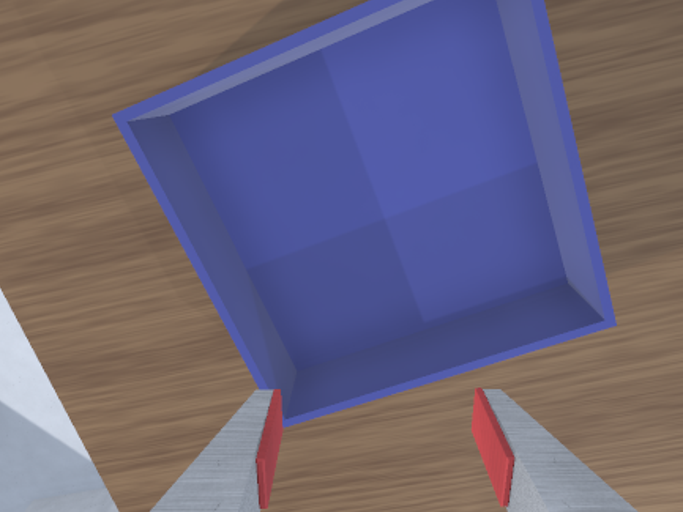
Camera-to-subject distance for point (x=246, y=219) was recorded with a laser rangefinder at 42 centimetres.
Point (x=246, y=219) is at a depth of 42 centimetres.
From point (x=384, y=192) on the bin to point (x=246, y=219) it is 11.9 centimetres.
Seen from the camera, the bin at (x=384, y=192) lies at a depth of 40.6 centimetres.
